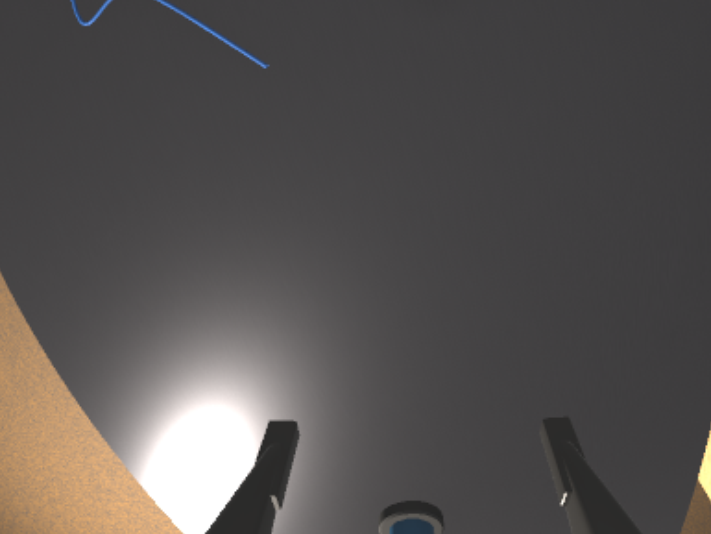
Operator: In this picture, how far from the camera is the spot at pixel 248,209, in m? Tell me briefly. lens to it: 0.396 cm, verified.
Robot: That 0.396 cm doesn't fit this picture. I'd estimate 0.396m.
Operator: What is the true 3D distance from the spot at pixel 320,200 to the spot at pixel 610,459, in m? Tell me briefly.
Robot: Around 0.49m, point to point.
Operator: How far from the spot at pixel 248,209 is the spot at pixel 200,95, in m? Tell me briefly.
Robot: About 0.111m, straight-line.
